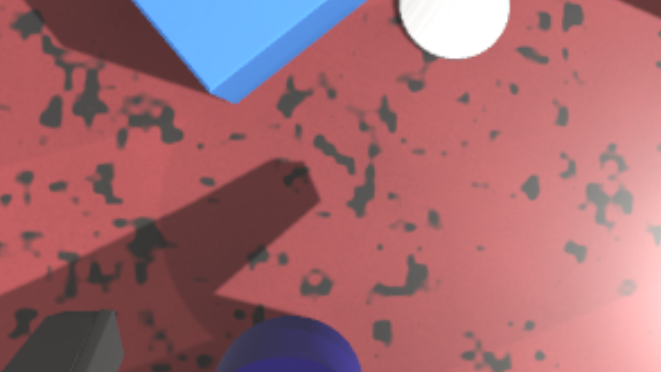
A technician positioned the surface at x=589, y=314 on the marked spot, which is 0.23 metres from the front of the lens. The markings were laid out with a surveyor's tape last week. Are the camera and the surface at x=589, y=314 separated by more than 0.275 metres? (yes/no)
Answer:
no
